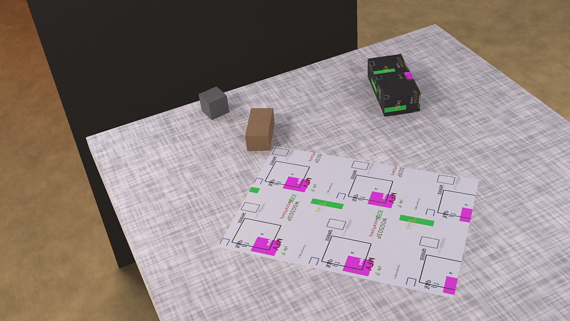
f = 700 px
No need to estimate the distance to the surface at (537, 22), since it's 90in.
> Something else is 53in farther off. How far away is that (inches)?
143in
